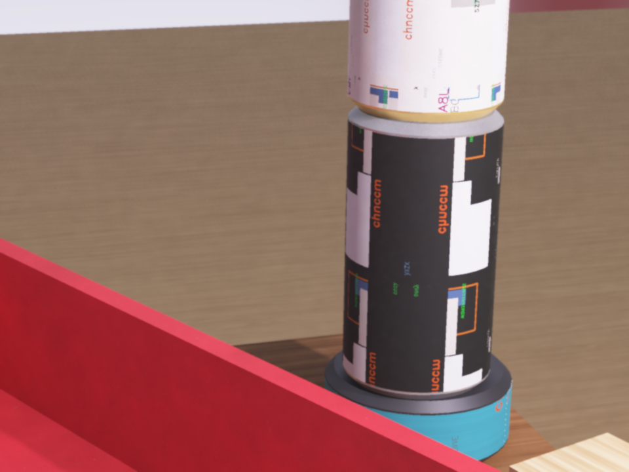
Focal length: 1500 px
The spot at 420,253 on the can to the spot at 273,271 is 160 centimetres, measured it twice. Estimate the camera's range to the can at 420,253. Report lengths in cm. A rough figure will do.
46
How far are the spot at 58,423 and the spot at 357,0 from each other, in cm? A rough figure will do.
18
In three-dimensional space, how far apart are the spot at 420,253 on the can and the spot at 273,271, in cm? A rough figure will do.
160
